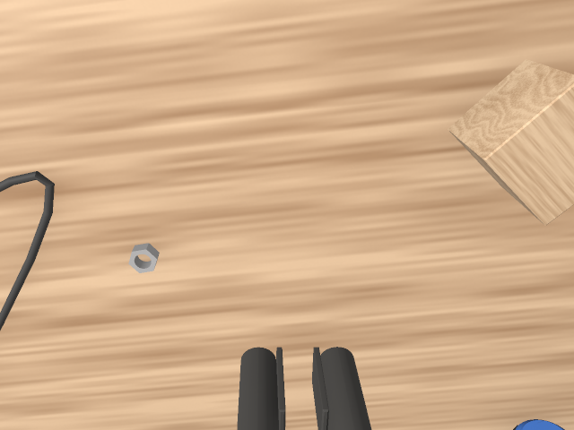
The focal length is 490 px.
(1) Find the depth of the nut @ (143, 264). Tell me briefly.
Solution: 18.5 centimeters from the camera.
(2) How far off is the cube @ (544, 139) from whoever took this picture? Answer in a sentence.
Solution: The cube @ (544, 139) sits about 14 centimeters away.
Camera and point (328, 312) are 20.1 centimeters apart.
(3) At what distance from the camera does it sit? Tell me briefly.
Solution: 20.1 centimeters from the camera.
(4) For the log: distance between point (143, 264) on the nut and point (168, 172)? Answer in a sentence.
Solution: I get 3.8 centimeters.
